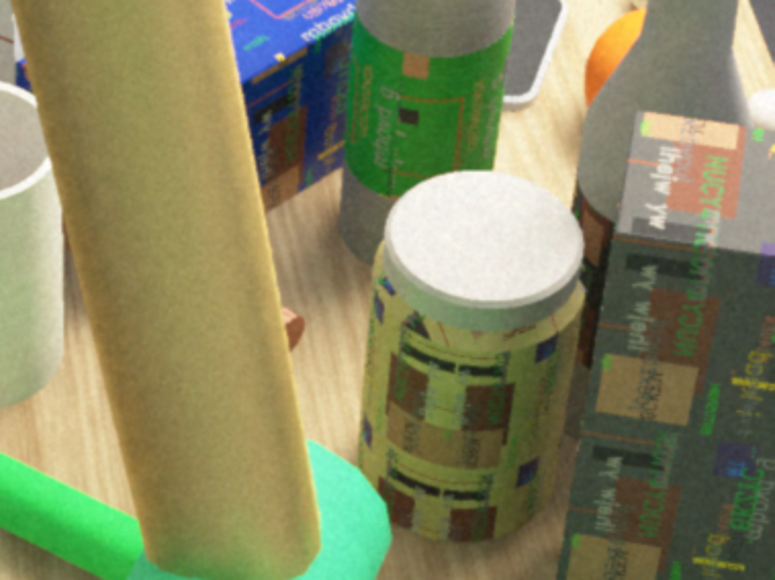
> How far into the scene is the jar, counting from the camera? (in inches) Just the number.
41
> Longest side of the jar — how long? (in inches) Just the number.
5.4
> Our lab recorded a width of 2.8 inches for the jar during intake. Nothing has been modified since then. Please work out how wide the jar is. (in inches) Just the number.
2.8
